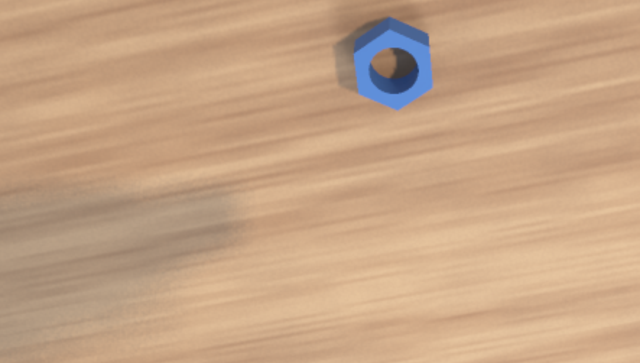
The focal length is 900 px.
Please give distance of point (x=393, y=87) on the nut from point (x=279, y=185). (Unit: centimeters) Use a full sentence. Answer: The vector from point (x=393, y=87) on the nut to point (x=279, y=185) has a length of 4 centimetres.
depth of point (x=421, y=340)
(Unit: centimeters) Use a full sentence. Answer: In camera coordinates, point (x=421, y=340) has a depth of 24 centimetres.
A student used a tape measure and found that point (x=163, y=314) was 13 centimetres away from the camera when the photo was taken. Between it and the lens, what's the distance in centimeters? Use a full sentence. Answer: The z-distance from the camera to point (x=163, y=314) is 13 centimetres.
